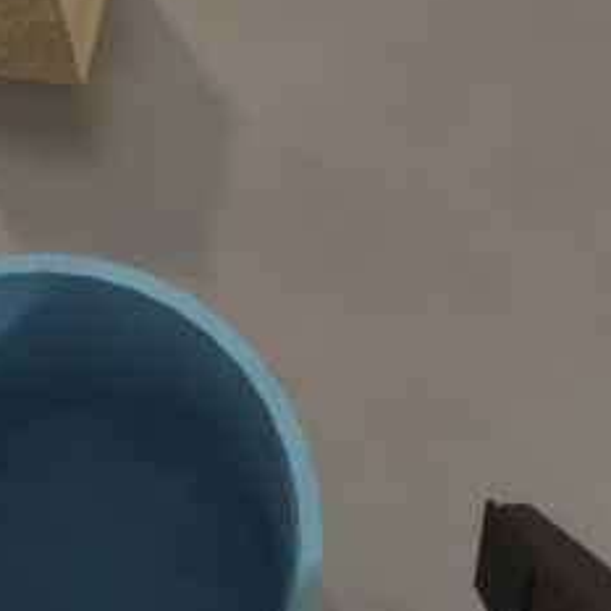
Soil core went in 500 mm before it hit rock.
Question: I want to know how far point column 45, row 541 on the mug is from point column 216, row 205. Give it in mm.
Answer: Roughly 90 mm in a straight line.

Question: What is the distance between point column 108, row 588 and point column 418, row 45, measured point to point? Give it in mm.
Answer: Looks like 154 mm.

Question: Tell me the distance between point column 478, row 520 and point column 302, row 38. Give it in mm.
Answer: About 127 mm apart.

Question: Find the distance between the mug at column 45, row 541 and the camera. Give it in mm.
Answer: Looks like 239 mm.

